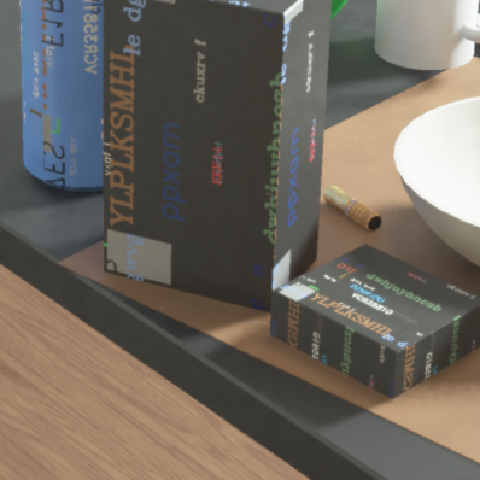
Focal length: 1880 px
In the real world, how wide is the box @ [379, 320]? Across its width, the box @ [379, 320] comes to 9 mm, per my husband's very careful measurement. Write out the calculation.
9 mm can't be right, so I'll go by the picture.
Distance from the camera ≈ 96.5 cm
Endpoints: (292, 280), (460, 358)
Size in pixels = √((460 − 292)² + (358 − 280)²) = 185 px
True size = distance from the camera × size in pixels ÷ focal length = 96.5 × 185 ÷ 1880 = 9.5 cm
